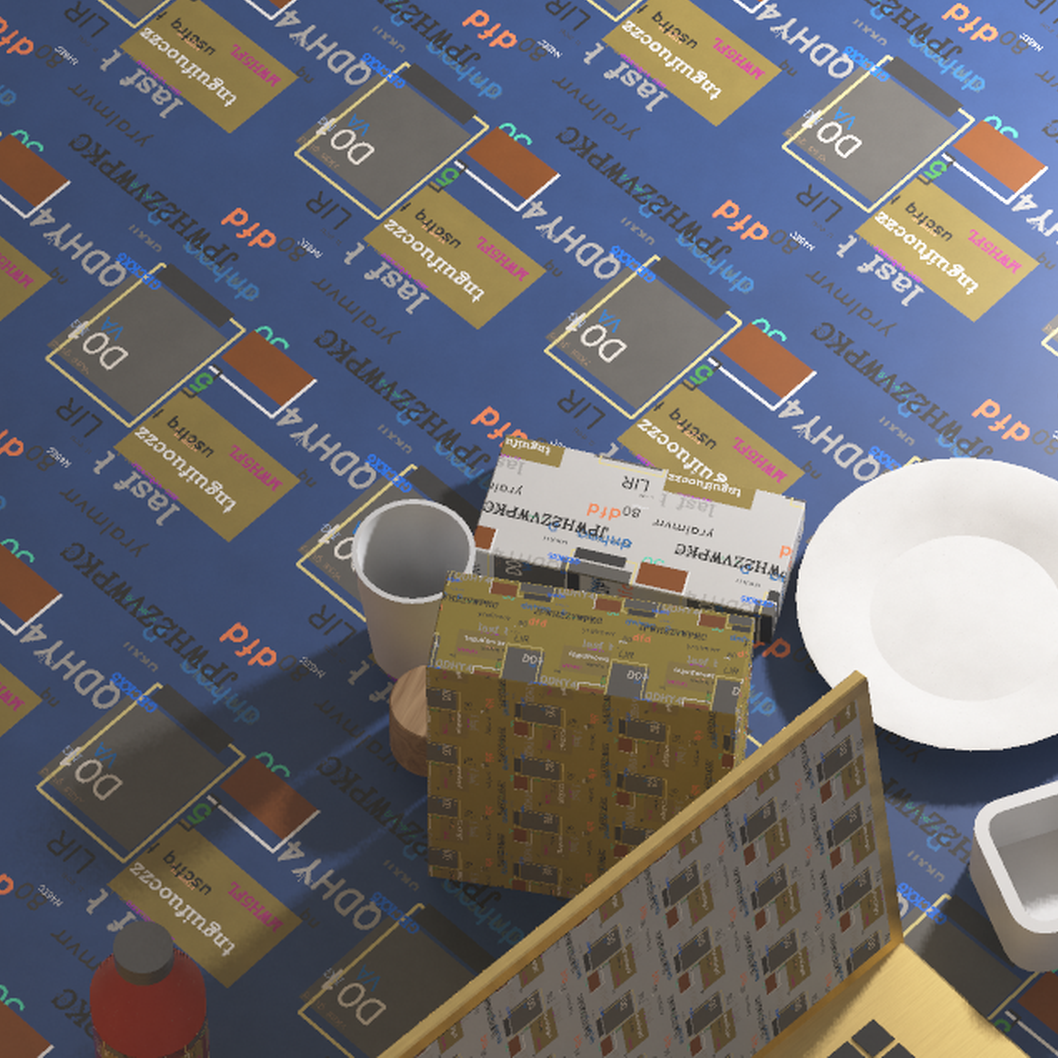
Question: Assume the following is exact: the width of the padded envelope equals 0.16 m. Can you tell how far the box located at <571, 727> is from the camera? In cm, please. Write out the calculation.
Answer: True size ~ 15.6 cm
Edges: (426, 721), (730, 768)
Apparent size = sqrt((730 - 426)**2 + (768 - 721)**2) = 308 px
Focal length ~ 6310 px
Depth = focal length * true size / apparent size = 6310 * 15.6 / 308 = 319.6 cm
